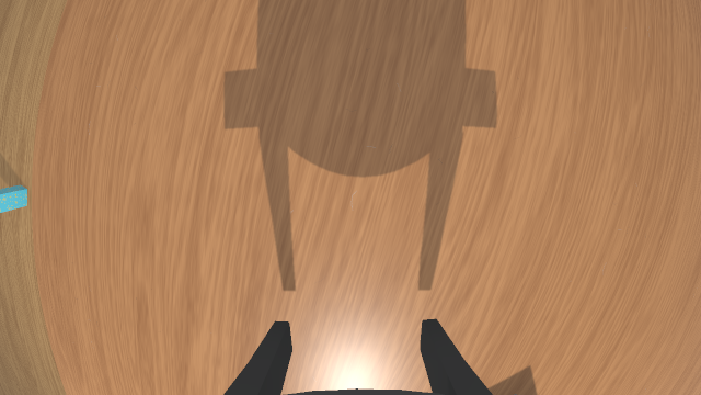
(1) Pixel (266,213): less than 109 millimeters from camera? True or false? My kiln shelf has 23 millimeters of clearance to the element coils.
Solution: False
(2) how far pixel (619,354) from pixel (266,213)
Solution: 256 millimeters
